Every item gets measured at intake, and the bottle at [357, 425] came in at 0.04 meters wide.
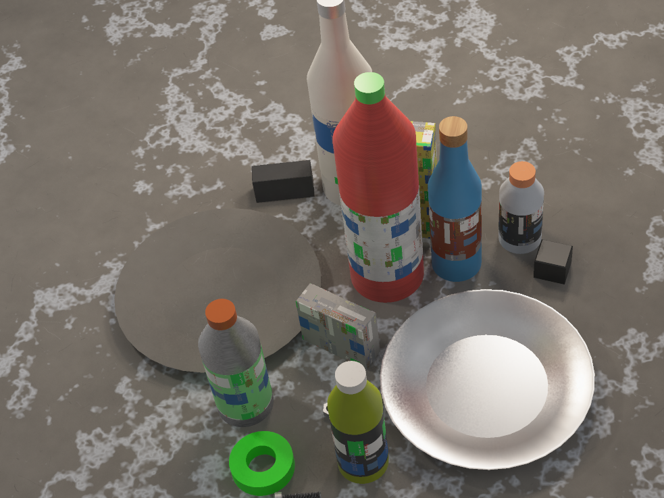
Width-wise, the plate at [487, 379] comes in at 0.18 meters.
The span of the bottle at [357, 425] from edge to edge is 0.04 meters.
